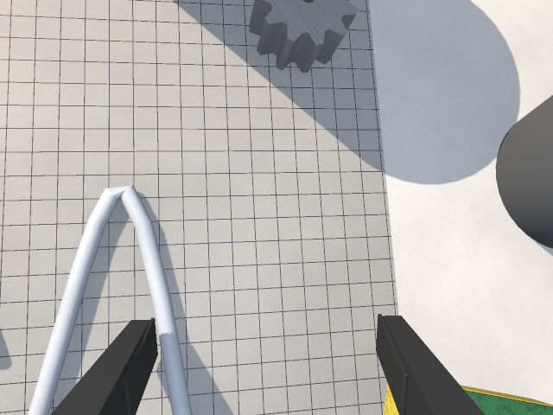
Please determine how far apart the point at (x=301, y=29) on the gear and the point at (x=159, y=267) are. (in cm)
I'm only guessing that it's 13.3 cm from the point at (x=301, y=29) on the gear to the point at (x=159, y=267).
Just about 10 cm.
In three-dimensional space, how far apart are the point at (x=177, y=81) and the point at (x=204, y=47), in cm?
Around 1.8 cm, point to point.
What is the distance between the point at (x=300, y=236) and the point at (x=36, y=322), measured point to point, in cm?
That's roughly 9.9 cm.
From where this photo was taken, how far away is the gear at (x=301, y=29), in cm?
Its depth is about 18 cm.
